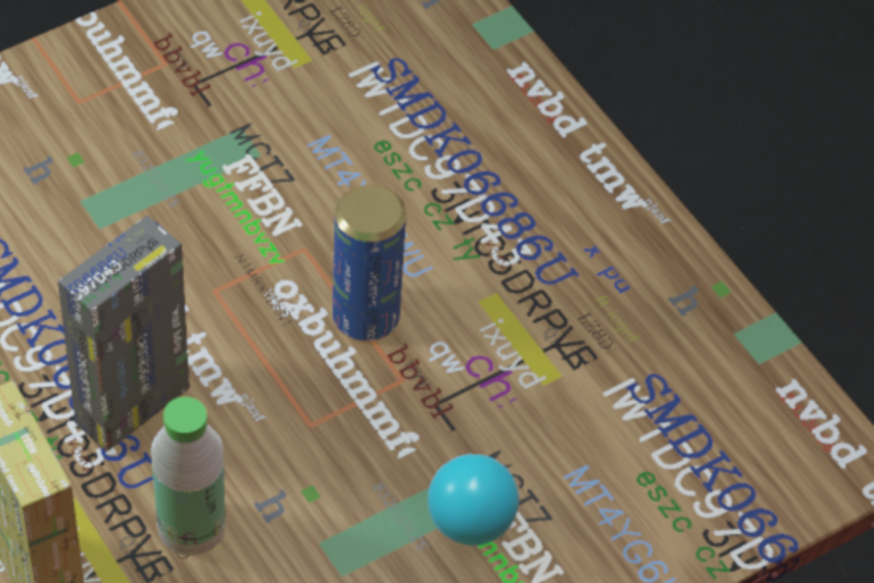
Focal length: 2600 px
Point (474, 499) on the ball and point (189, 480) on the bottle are 0.7 feet apart.
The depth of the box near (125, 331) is 6.1 feet.
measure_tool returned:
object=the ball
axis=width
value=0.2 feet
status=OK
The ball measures 0.2 feet across.
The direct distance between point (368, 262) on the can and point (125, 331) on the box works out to 0.6 feet.
